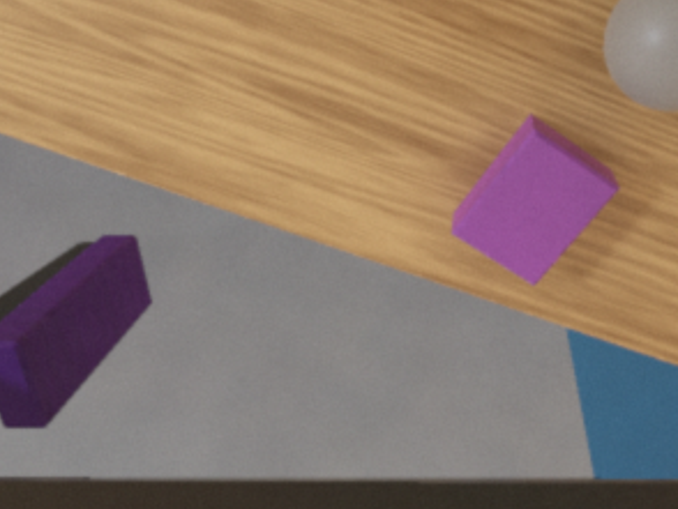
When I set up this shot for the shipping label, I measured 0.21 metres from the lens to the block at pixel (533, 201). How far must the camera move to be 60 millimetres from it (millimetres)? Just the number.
150
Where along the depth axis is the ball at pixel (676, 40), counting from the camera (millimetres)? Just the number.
154
